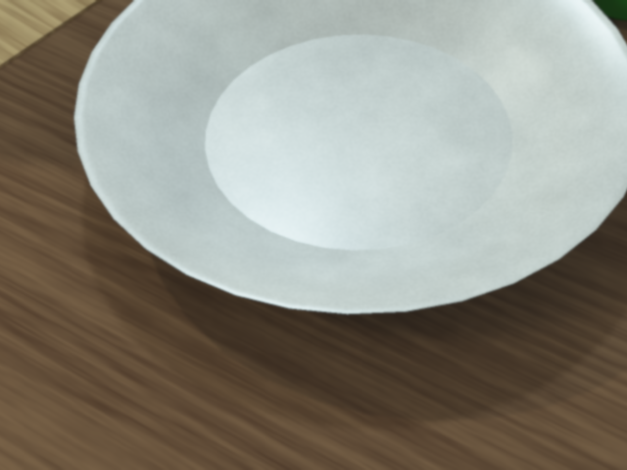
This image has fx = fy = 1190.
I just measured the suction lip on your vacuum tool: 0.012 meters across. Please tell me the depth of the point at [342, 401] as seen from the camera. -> 0.299 meters
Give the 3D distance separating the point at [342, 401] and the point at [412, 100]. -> 0.108 meters
